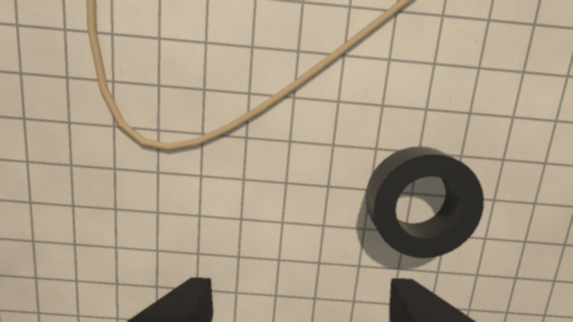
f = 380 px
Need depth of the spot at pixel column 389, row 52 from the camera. It's about 186 mm away.
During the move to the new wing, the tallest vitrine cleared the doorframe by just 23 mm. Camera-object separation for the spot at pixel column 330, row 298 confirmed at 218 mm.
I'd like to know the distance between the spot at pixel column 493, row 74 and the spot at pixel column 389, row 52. Straight line: 54 mm.
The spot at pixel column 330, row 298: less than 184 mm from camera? No
